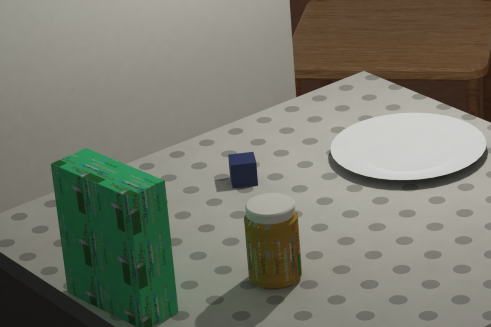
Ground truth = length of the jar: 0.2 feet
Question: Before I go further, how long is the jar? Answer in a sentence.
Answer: The overall length of the jar works out to 0.2 feet.

